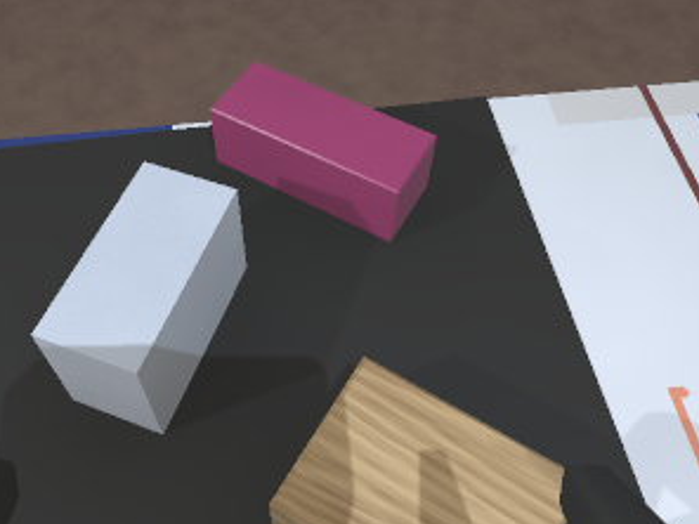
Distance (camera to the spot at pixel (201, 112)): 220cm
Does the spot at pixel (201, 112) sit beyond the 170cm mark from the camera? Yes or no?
yes

